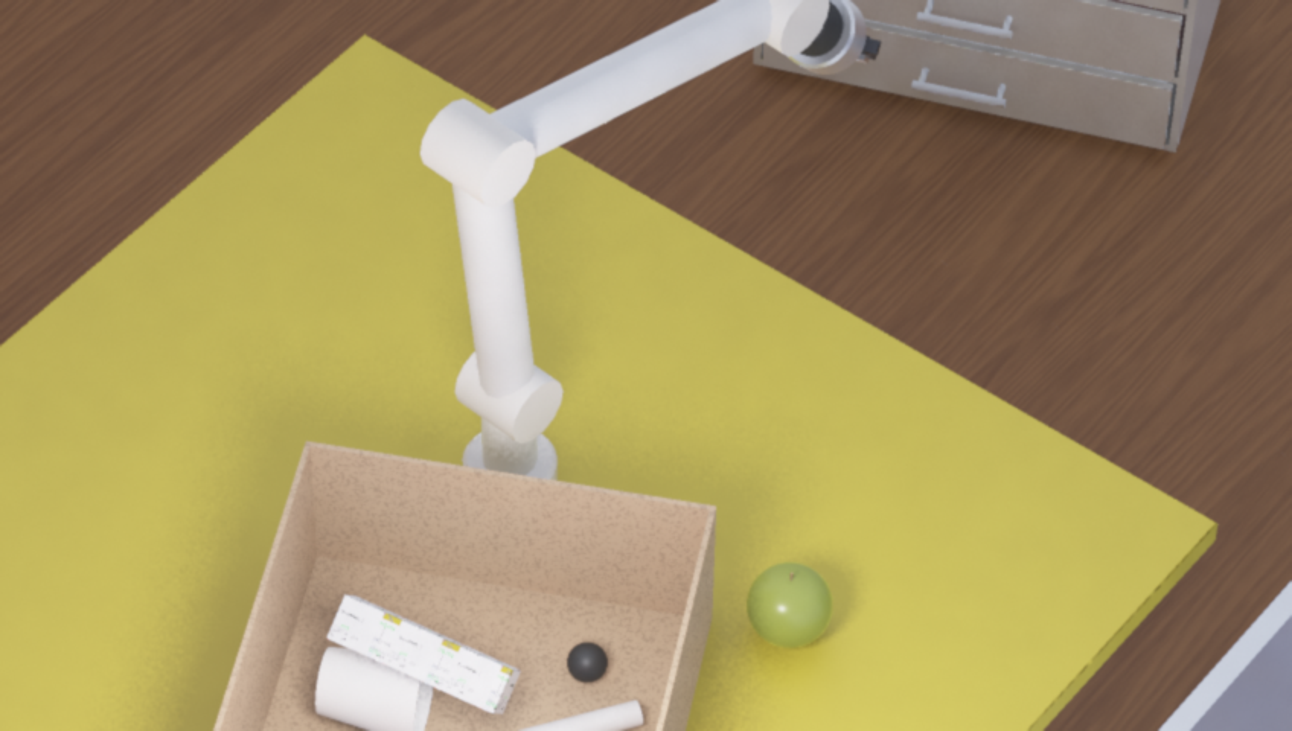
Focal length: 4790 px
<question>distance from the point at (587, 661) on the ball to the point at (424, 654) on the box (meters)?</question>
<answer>0.19m</answer>
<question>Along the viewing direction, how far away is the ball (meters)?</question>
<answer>4.58m</answer>
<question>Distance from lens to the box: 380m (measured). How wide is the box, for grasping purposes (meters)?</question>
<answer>0.05m</answer>
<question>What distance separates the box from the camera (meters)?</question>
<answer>That 380m doesn't fit this picture. I'd estimate 4.46m.</answer>
